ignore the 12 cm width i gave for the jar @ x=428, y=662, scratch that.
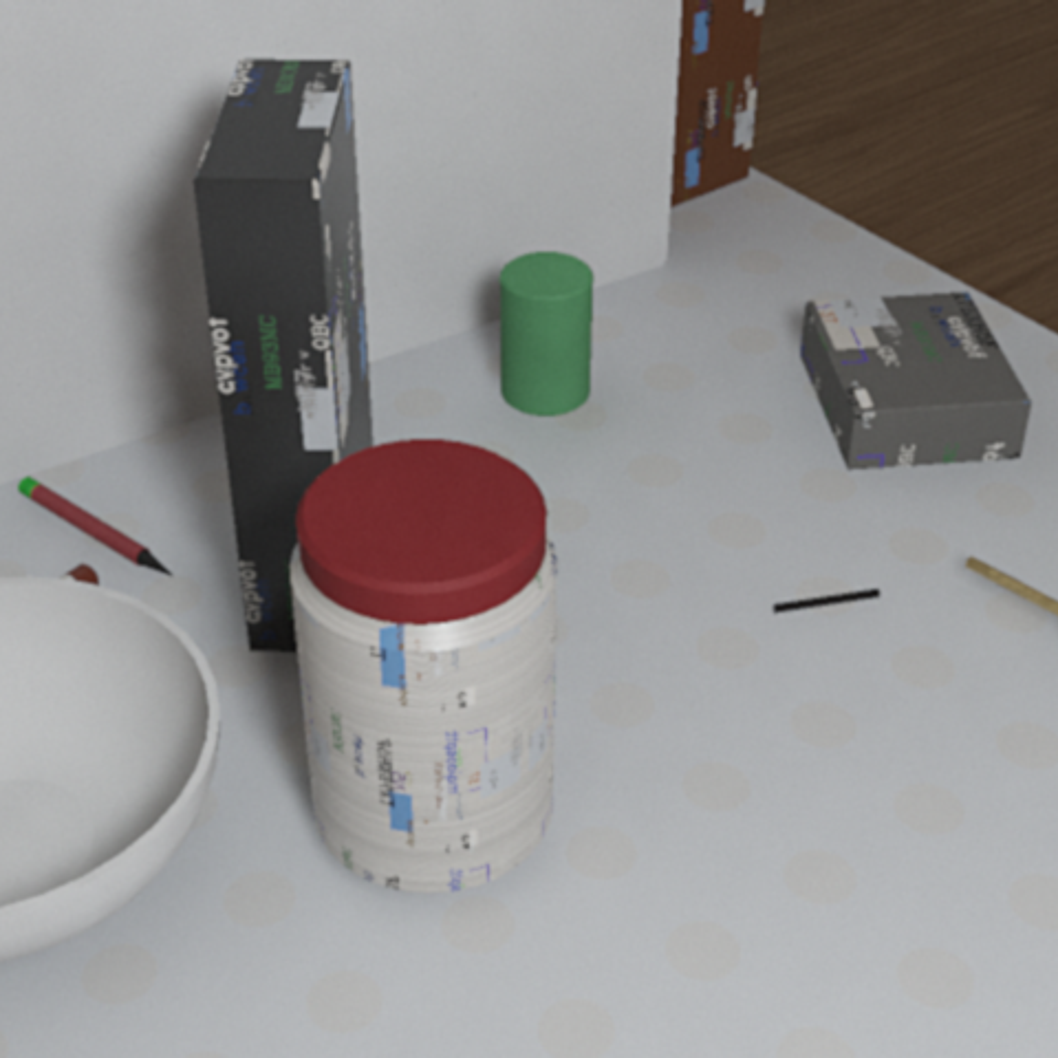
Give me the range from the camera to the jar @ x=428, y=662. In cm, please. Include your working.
Real span ≈ 7.3 cm
Endpoints: (300, 665), (554, 665)
Span in pixels = 554 - 300 = 254 px
Focal length ≈ 1870 px
Distance from the camera = focal length × real span / span in pixels = 1870 × 7.3 / 254 = 53.7 cm
